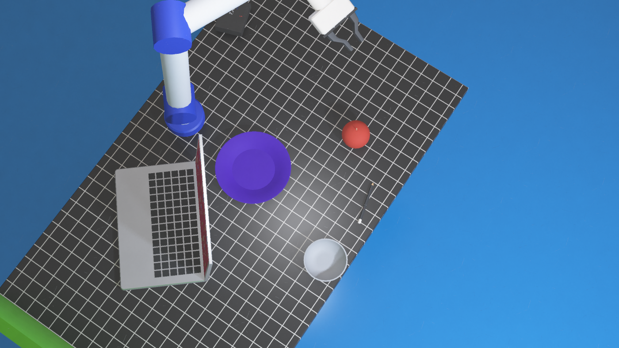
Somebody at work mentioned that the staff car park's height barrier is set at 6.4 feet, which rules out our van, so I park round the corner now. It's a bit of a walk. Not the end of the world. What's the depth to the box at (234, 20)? I'd estimate 7.6 feet.
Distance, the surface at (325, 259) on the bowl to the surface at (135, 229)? Somewhere around 1.5 feet.
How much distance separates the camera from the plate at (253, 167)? Close to 7.3 feet.
